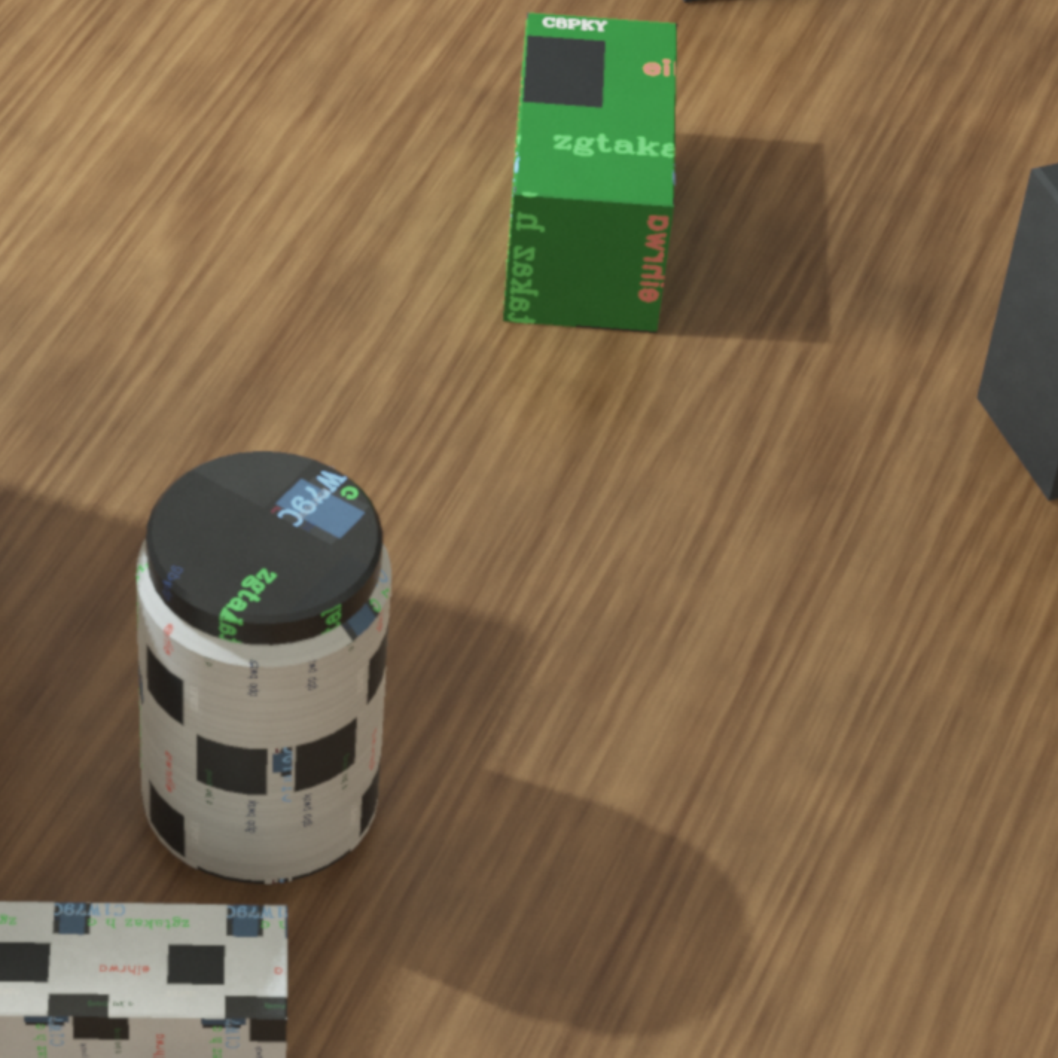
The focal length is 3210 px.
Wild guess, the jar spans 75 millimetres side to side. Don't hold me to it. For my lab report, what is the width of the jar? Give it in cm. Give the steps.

Distance from the camera ≈ 110.8 cm
Edges: (139, 667), (384, 667)
Size in the image = 384 − 139 = 245 px
Real size = distance from the camera × size in the image / focal length = 110.8 × 245 / 3210 = 8.5 cm
